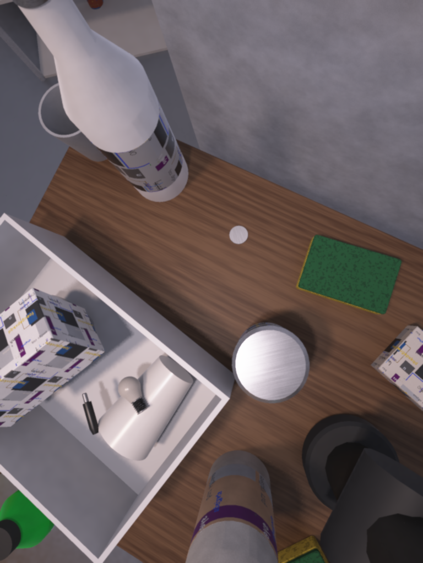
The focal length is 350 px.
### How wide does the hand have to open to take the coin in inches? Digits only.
0.9

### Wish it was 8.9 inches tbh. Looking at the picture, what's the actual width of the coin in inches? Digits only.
0.9

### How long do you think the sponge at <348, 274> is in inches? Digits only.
4.2

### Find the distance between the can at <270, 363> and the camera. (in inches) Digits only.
13.3

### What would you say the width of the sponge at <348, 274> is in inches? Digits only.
2.7

